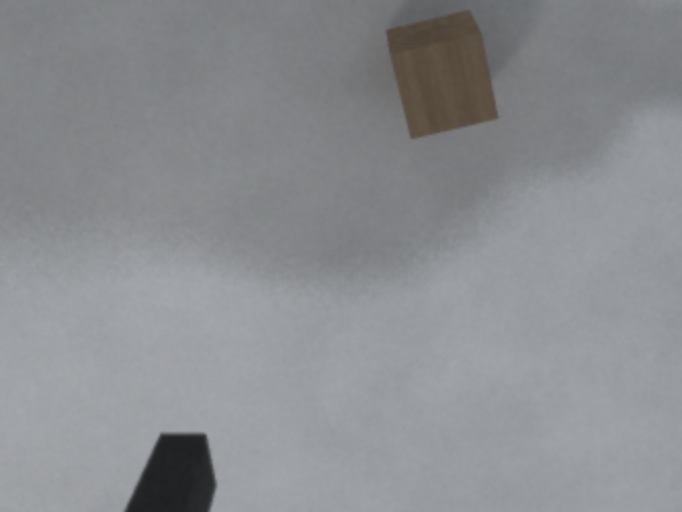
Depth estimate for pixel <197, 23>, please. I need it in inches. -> 8.8
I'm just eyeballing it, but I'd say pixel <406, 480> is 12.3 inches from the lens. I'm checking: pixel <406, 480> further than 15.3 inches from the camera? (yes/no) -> no
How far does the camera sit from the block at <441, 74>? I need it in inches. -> 8.2
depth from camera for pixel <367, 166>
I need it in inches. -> 9.6
